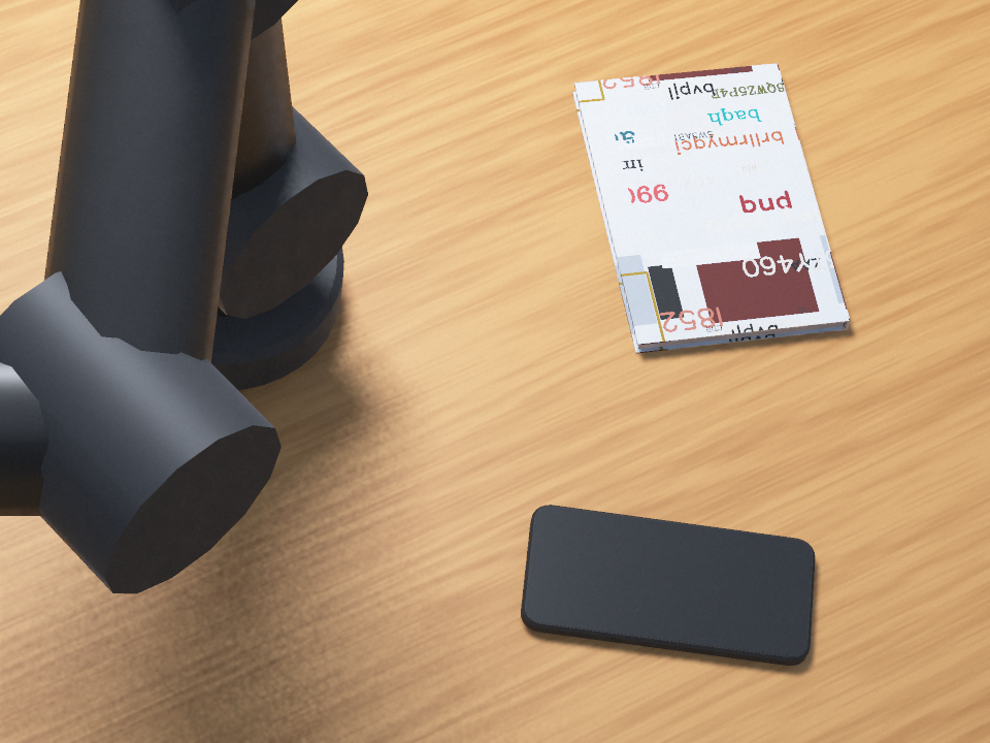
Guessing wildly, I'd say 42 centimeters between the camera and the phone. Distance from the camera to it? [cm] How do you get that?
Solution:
Physical span ≈ 14.9 cm
Edge pixels: (526, 565), (811, 604)
Apparent span = √((811 − 526)² + (604 − 565)²) = 288 px
Focal length ≈ 3370 px
Distance = focal length × physical span ÷ apparent span = 3370 × 14.9 ÷ 288 = 174.4 cm
